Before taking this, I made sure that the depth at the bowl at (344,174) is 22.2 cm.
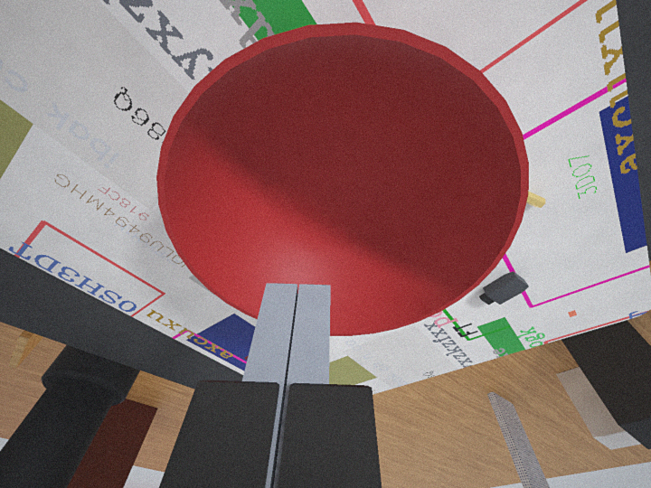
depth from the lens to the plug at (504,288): 28.8 cm
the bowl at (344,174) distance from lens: 22.2 cm
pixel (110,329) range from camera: 37.6 cm
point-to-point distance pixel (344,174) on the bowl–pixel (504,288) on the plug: 19.9 cm
